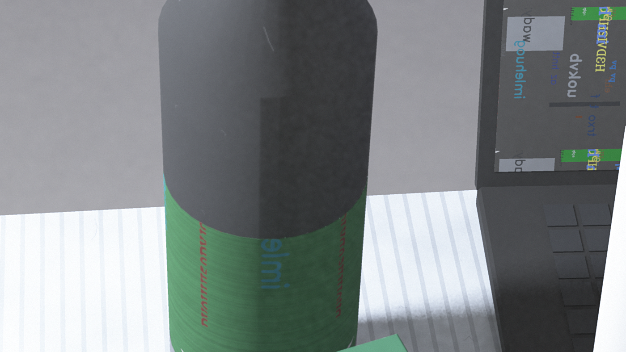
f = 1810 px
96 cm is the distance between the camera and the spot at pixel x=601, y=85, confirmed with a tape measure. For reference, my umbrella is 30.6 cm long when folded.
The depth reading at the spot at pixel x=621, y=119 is 96.9 cm.
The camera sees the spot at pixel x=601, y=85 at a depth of 96 cm.
